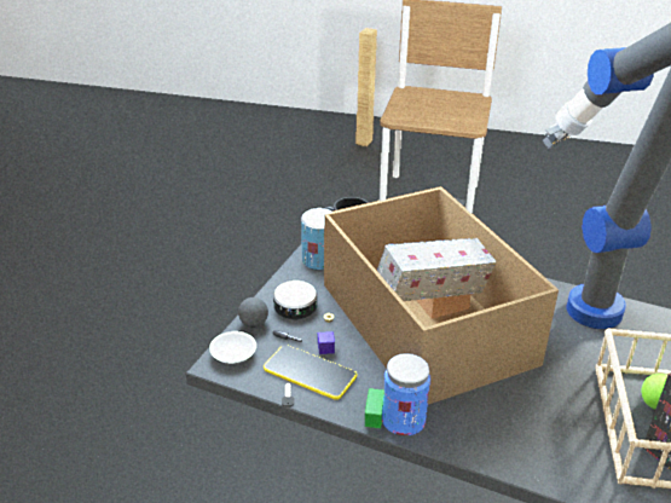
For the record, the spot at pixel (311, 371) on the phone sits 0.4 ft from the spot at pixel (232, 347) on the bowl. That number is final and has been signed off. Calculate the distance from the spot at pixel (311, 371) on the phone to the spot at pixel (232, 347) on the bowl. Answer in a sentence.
It comes to 0.4 ft.
